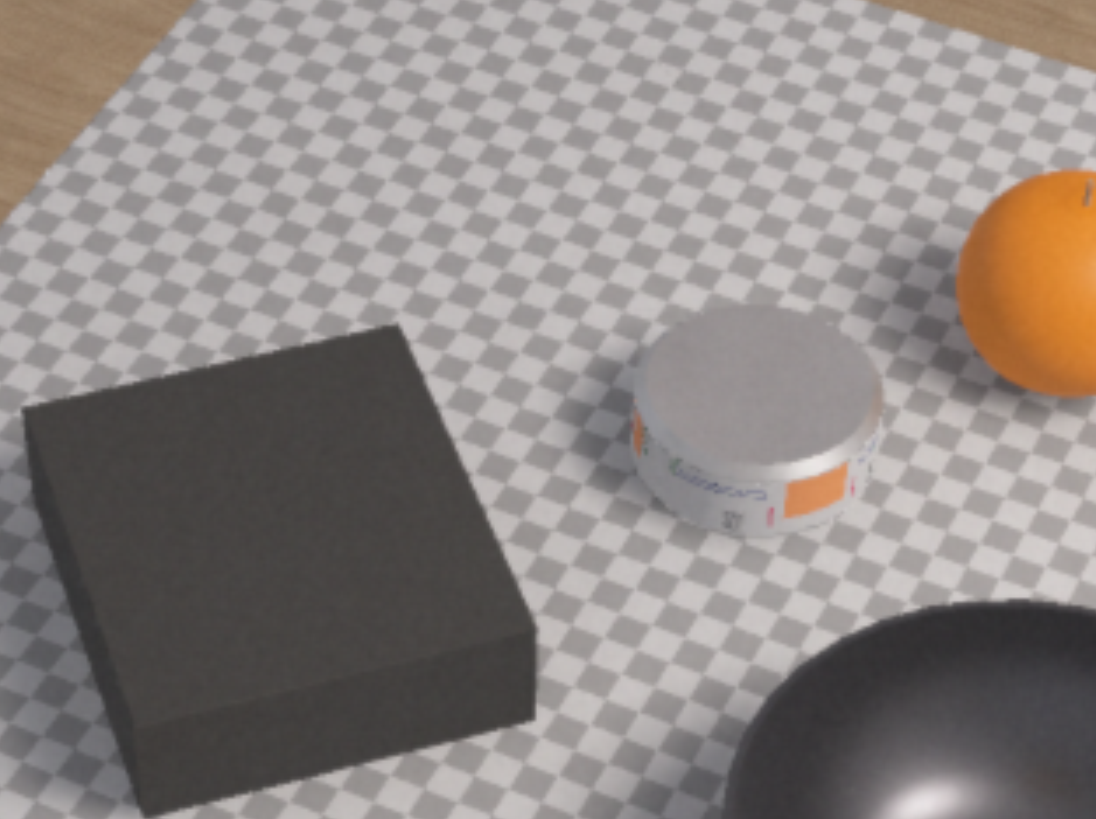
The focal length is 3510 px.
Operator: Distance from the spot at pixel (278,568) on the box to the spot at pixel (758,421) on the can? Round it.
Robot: around 18 centimeters
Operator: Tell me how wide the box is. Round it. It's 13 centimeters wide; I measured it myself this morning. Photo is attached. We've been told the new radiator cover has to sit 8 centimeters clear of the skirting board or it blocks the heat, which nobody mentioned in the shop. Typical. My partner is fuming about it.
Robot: 13 centimeters
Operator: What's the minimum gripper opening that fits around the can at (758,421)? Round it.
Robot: around 8 centimeters
